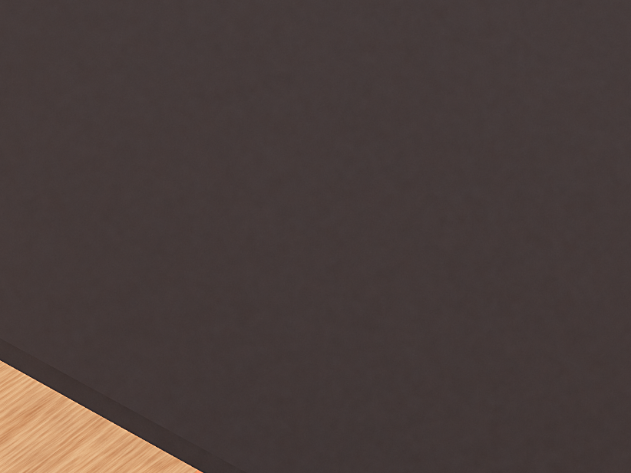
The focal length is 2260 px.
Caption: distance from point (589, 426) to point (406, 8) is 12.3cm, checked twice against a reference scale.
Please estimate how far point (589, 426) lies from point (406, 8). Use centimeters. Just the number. 12.3
